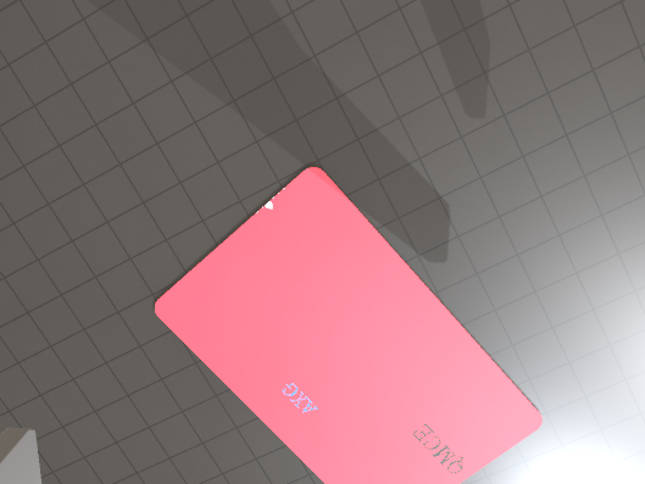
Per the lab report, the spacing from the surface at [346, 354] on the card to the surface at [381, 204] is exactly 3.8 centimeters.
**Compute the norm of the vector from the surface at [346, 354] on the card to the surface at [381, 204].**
It's 3.8 centimeters, as stated.

